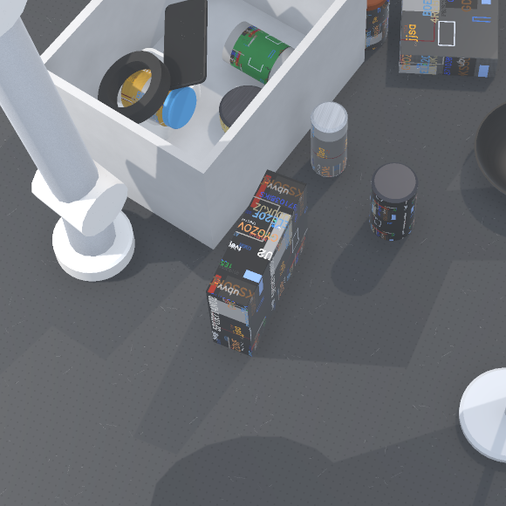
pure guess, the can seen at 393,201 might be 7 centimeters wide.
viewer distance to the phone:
226 centimeters
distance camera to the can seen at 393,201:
217 centimeters
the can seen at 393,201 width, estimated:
6 centimeters
